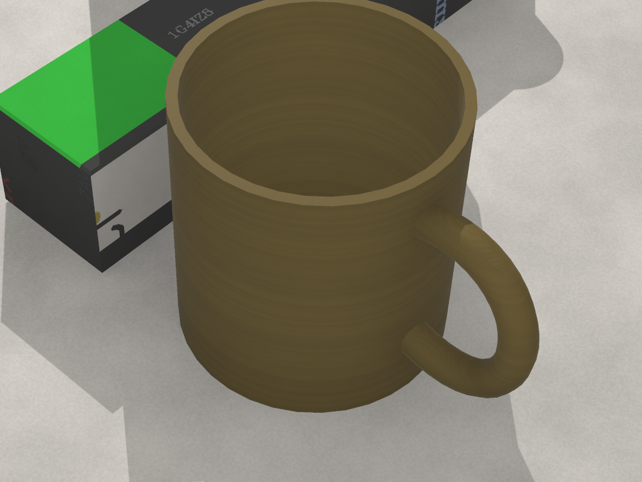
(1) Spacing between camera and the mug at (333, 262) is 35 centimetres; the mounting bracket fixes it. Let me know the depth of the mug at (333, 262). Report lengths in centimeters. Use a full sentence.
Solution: The mug at (333, 262) has a depth from the camera of 35 cm.
